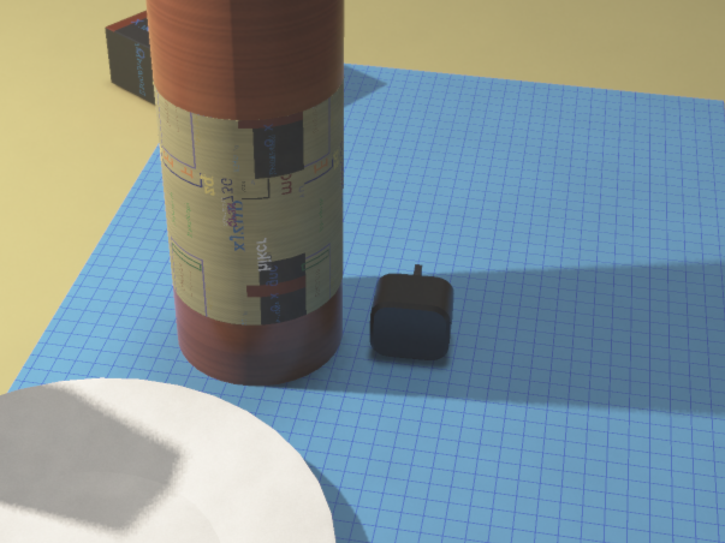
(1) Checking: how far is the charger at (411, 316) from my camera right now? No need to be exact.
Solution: about 64 cm
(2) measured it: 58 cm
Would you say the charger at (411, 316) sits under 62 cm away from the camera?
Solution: yes
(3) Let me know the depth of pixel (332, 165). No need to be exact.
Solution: about 53 cm
